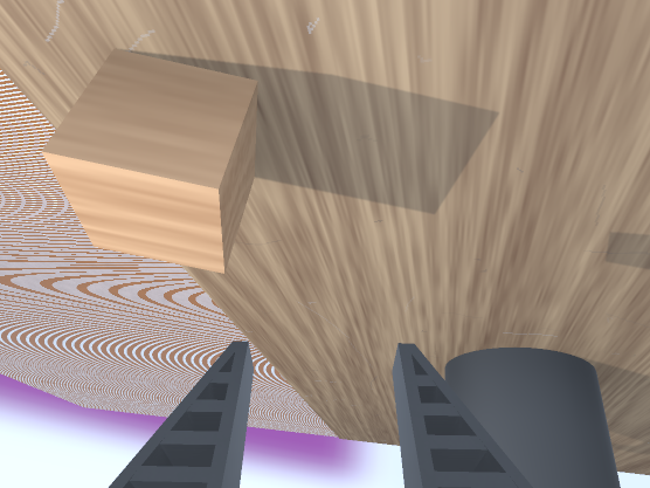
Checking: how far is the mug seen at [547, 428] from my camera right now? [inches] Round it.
8 inches
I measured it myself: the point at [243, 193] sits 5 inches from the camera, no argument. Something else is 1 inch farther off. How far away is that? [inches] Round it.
6 inches
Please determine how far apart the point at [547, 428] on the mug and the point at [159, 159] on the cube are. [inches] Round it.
8 inches
